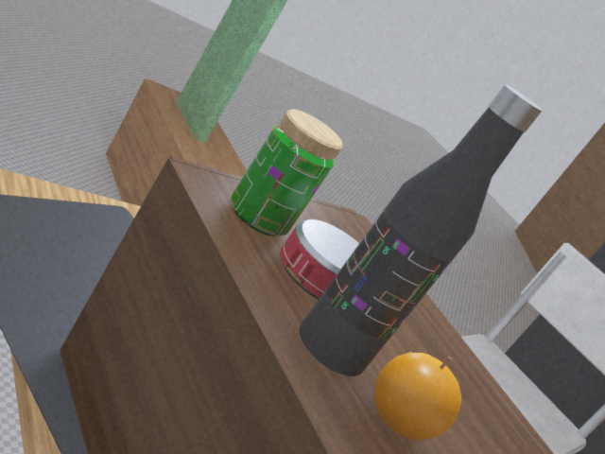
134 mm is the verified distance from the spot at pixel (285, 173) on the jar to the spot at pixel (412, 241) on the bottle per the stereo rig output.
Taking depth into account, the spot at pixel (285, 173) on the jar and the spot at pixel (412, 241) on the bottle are 134 mm apart.
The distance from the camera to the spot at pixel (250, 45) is 1895 mm.
